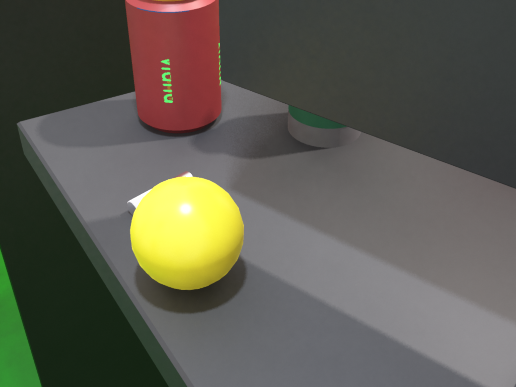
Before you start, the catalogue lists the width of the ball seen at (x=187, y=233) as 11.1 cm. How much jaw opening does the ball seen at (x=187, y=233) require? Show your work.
True span = 11.1 cm, as given
So the width is 11.1 cm.
